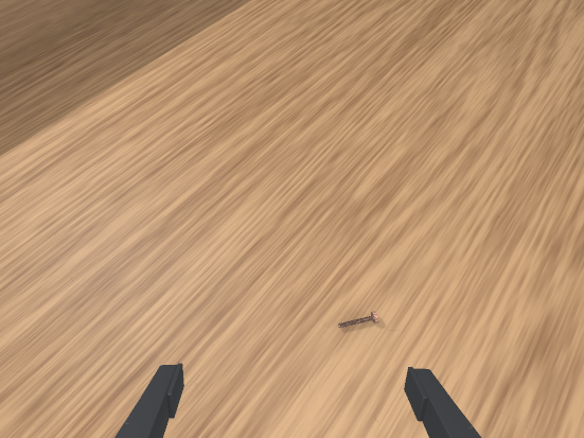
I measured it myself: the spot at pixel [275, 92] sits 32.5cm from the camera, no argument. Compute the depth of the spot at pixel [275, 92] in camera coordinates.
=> 32.5cm.
